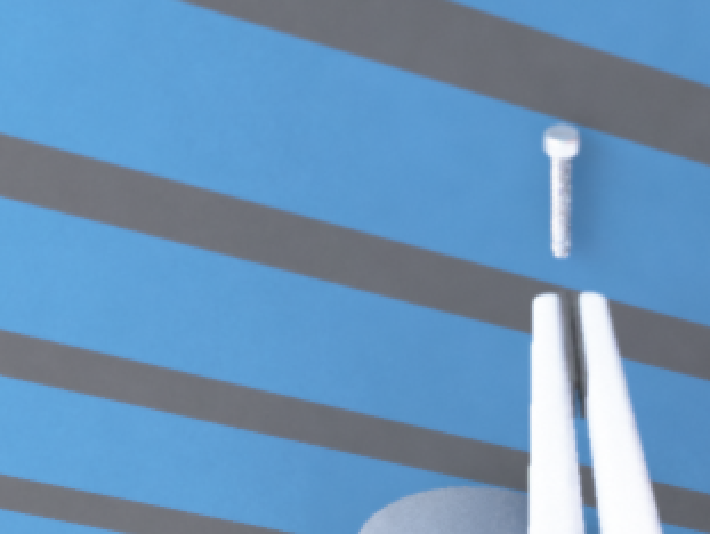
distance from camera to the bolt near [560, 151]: 14.6 cm
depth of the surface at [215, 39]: 14.6 cm
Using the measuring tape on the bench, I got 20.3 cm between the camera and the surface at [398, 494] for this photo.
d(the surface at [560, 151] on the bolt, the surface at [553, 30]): 1.8 cm
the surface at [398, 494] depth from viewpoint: 20.3 cm
